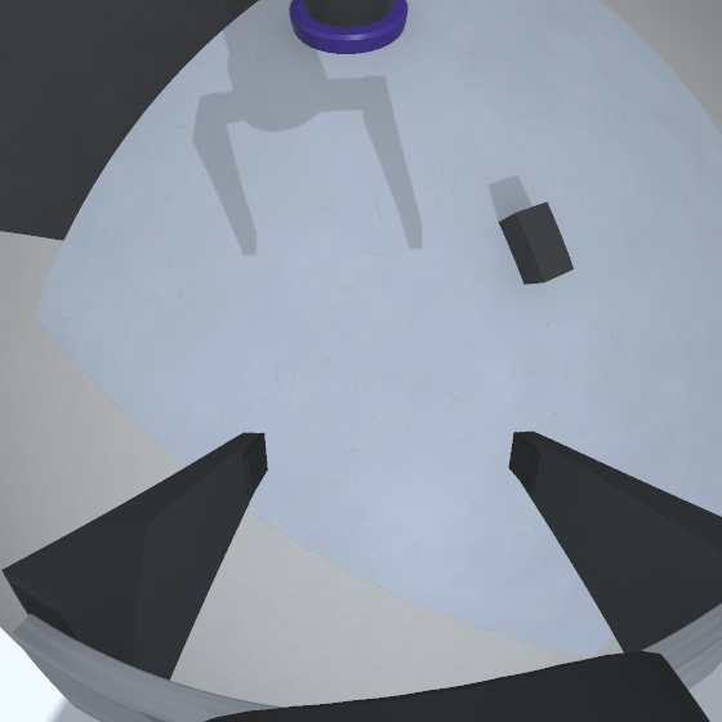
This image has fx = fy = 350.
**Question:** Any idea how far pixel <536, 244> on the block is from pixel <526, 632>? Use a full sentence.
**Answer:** A string stretched from pixel <536, 244> on the block to pixel <526, 632> would measure 39.4 centimeters.

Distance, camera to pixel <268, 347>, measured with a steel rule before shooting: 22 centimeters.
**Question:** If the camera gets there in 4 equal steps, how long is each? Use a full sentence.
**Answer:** That comes to 5.5 centimeters.

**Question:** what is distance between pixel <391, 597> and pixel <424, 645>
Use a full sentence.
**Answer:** The vector from pixel <391, 597> to pixel <424, 645> has a length of 37.7 centimeters.

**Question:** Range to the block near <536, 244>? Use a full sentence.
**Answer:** The depth at the block near <536, 244> is 18.3 centimeters.

